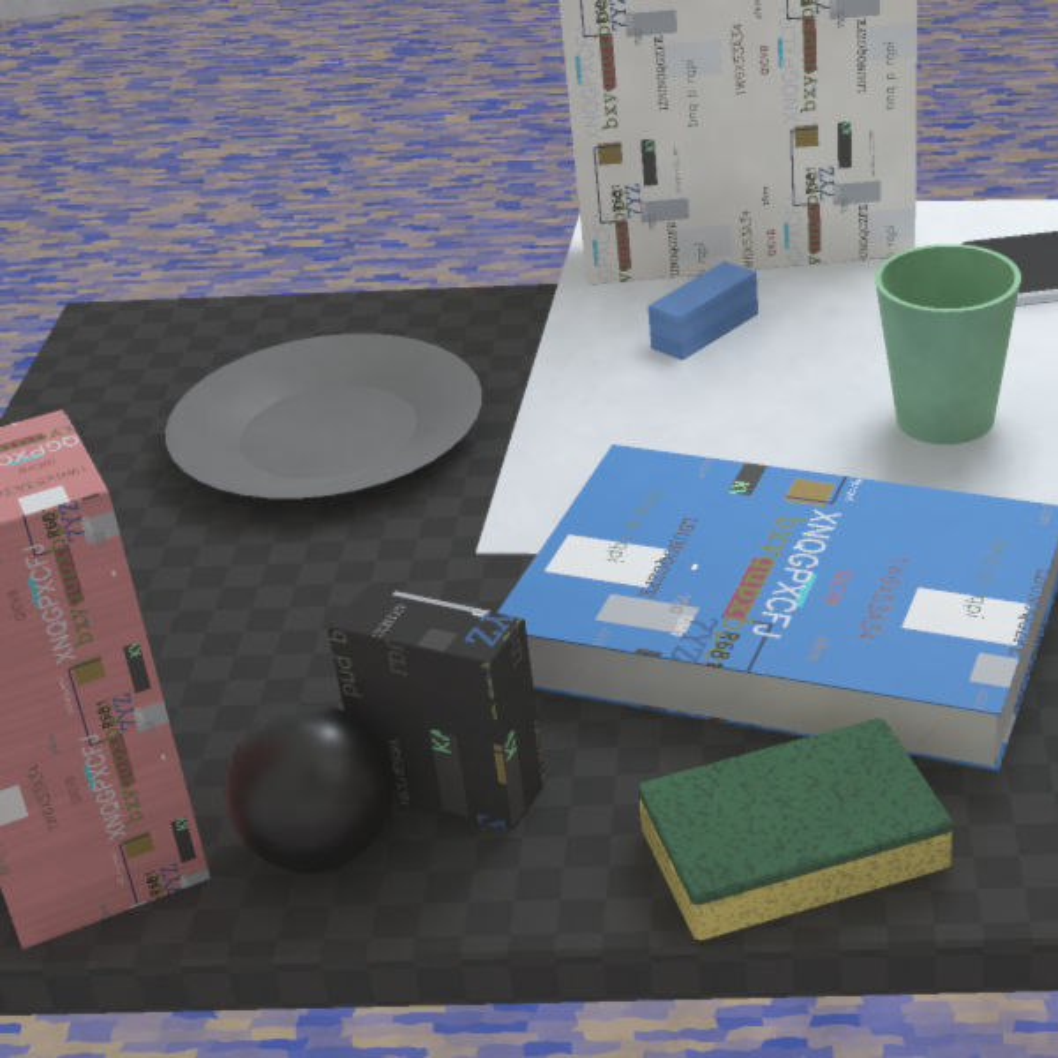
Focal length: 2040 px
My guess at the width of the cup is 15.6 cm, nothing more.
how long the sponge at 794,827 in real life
Approx. 11 cm
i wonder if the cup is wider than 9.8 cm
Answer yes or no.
No
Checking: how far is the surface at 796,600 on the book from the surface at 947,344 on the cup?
Approx. 18.6 cm
